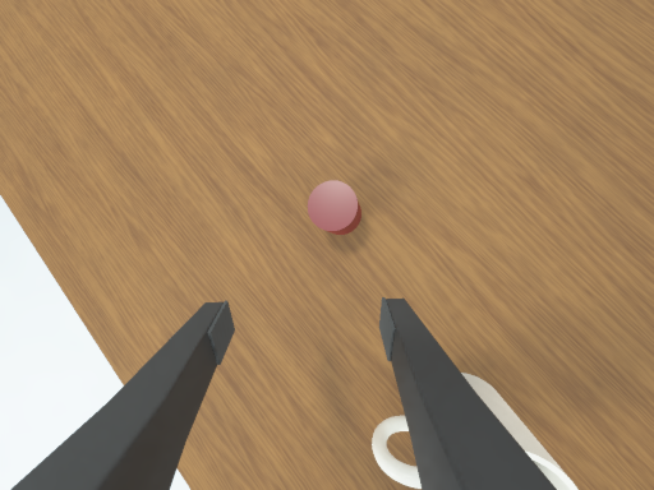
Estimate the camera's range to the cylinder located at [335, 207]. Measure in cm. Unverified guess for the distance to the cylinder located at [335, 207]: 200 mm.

19 cm

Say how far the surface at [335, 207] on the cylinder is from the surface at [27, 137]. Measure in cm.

41.2 cm

